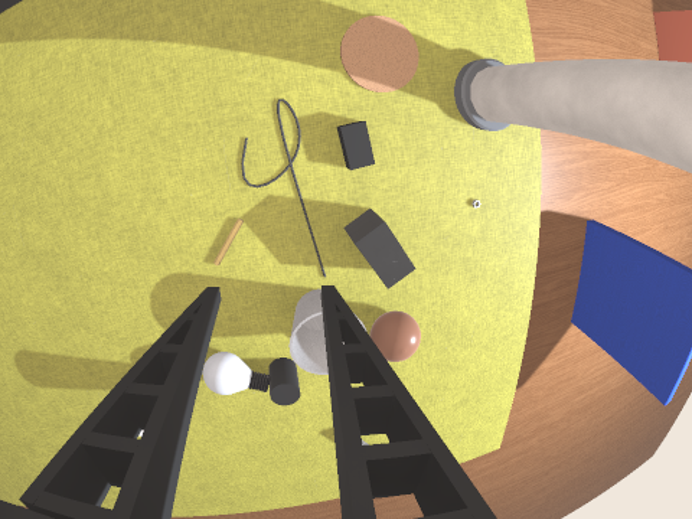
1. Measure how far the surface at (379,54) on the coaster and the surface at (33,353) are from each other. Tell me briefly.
Close to 63.6 centimetres.
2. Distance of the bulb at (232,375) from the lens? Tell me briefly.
Maybe 41.9 centimetres.
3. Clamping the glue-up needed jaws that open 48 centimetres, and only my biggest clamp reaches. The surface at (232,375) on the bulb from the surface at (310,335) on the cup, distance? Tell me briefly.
Roughly 11.2 centimetres in a straight line.
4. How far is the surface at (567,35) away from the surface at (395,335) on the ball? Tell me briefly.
Around 147.3 centimetres, point to point.
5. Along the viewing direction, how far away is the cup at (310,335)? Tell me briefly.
That's 45.9 centimetres.
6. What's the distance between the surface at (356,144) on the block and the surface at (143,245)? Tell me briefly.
Somewhere around 27.2 centimetres.
